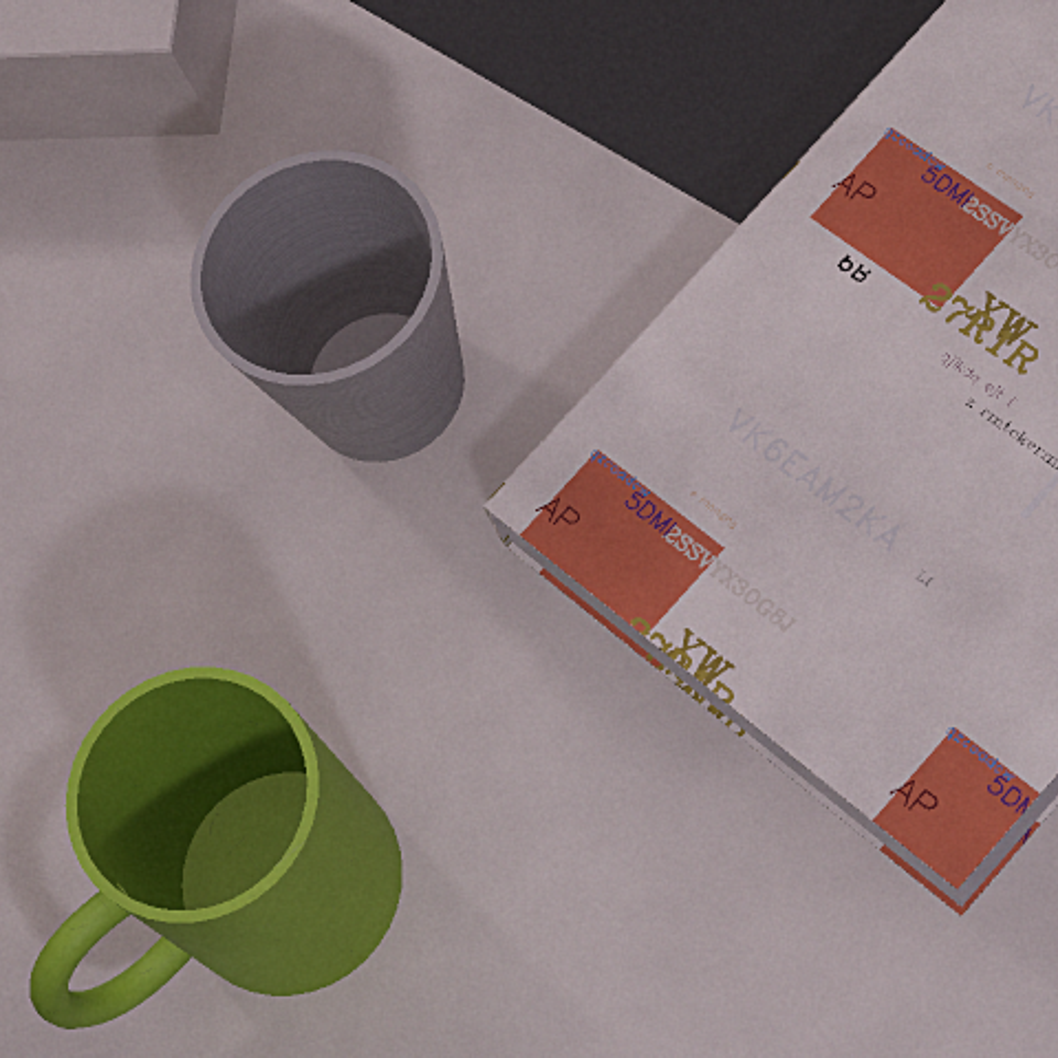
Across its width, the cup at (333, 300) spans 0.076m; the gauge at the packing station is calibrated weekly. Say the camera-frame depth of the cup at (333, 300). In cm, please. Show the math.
Physical span ≈ 7.6 cm (given)
Opposite edges: (204, 331), (447, 289)
Span in pixels = √((447 − 204)² + (331 − 289)²) = 247 px
Focal length ≈ 2640 px
Depth = focal length × physical span ÷ span in pixels = 2640 × 7.6 ÷ 247 = 81.2 cm
